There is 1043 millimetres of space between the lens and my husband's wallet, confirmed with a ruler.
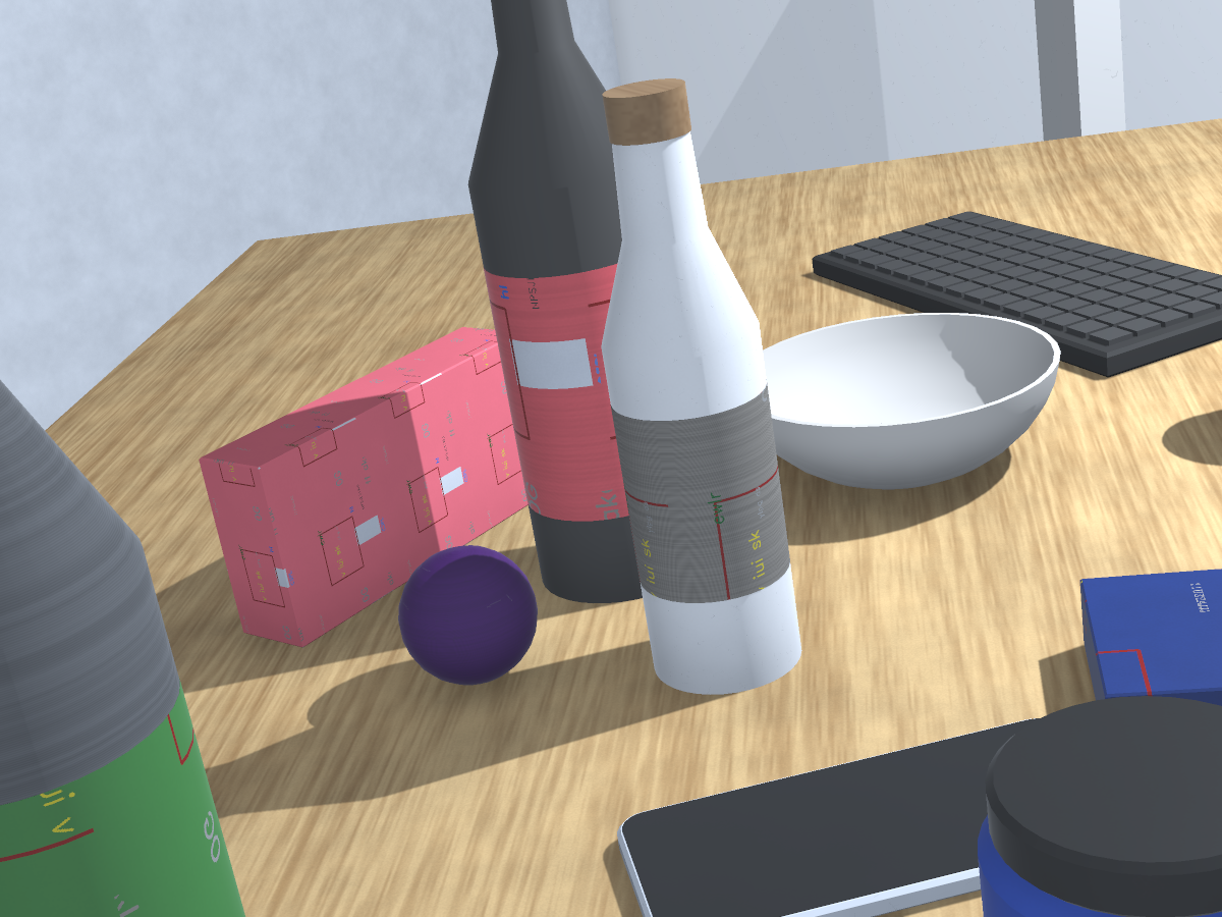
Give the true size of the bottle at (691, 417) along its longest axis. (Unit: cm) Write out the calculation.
Distance ≈ 65.7 cm
Endpoints: (645, 80), (728, 693)
Span in pixels = √((728 - 645)² + (693 - 80)²) = 619 px
Focal length ≈ 1760 px
Real span = distance · span in pixels / focal length = 65.7 · 619 / 1760 = 23.1 cm
